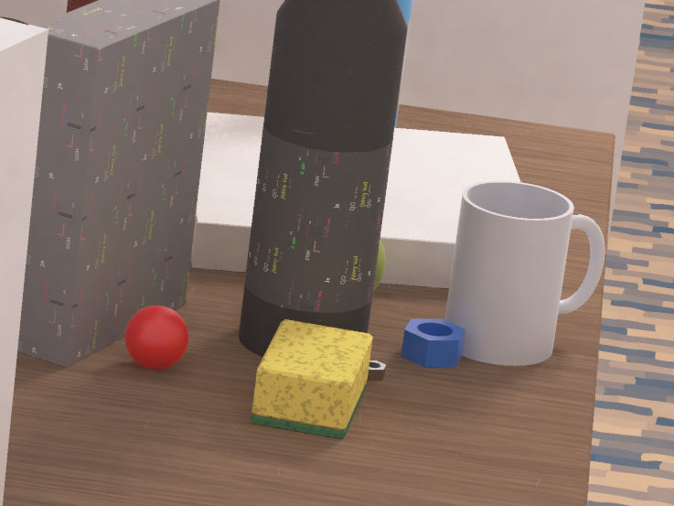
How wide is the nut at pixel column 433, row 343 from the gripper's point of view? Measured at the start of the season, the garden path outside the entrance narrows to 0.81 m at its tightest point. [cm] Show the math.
Distance ≈ 278.4 cm
Endpoints: (404, 339), (462, 347)
Span in pixels = √((462 − 404)² + (347 − 339)²) = 59 px
Focal length ≈ 4070 px
True span = distance × span in pixels ÷ focal length = 278.4 × 59 ÷ 4070 = 4.0 cm
